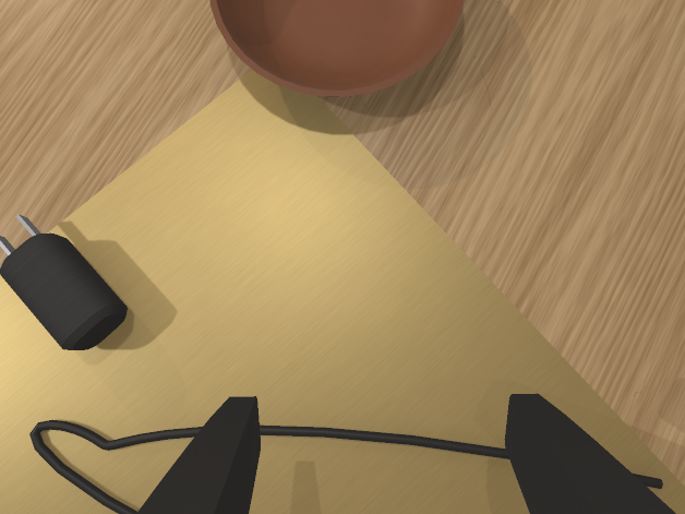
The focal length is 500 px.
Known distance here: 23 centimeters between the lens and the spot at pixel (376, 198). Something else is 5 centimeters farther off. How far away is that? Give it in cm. 28
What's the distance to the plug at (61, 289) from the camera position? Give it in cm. 19.9
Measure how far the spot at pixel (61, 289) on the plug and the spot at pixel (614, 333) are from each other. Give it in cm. 23.2
